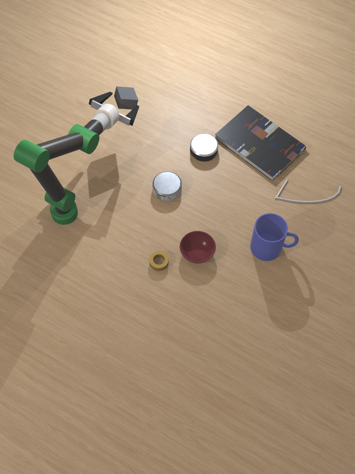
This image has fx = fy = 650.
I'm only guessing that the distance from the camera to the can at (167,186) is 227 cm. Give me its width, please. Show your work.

Distance ~ 186.9 cm
Edges: (152, 186), (181, 186)
Span in pixels = 181 - 152 = 29 px
Actual span = distance * span in pixels / focal length = 186.9 * 29 / 650 = 8.3 cm
